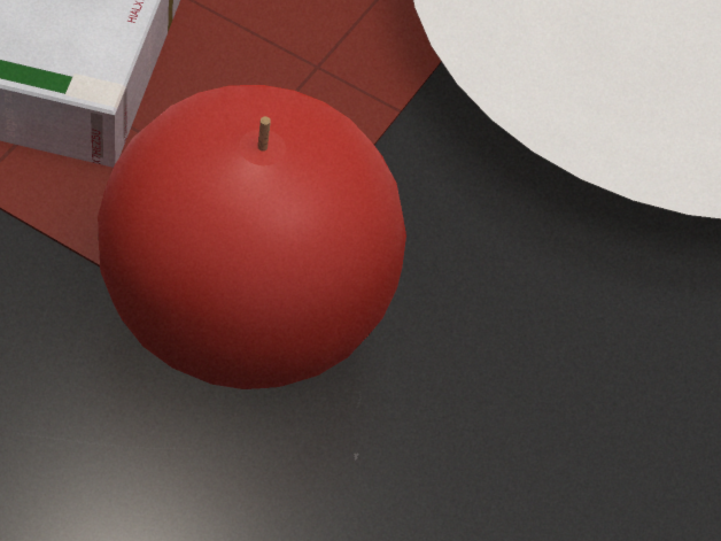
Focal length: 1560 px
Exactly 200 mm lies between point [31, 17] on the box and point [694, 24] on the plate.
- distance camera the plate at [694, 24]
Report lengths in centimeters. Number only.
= 47.8
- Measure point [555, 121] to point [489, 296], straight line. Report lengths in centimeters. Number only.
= 5.8
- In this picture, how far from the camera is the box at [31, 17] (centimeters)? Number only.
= 42
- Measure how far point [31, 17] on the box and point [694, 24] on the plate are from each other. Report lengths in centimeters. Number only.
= 20
